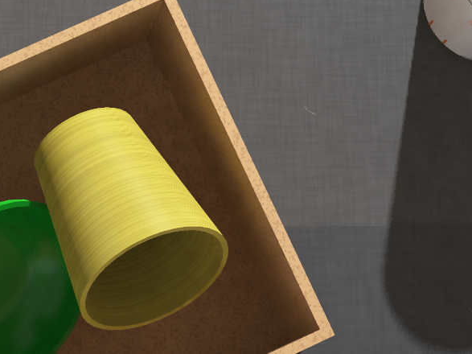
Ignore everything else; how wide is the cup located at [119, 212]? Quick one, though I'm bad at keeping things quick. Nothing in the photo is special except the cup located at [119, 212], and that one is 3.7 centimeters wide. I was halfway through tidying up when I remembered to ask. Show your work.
Actual size = 3.7 cm (from the question)
Answer: 3.7 cm
